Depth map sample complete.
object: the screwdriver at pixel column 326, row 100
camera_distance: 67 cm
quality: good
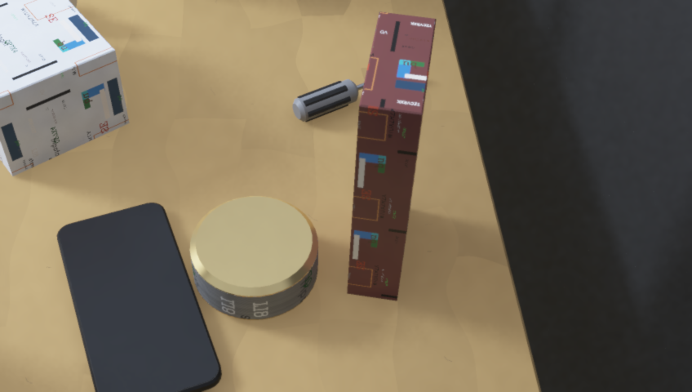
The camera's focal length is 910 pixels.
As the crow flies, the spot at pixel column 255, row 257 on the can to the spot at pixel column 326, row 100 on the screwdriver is 17 cm.
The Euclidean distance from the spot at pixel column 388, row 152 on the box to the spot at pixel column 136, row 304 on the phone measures 19 cm.
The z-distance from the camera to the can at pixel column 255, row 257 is 55 cm.
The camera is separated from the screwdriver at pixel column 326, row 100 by 67 cm.
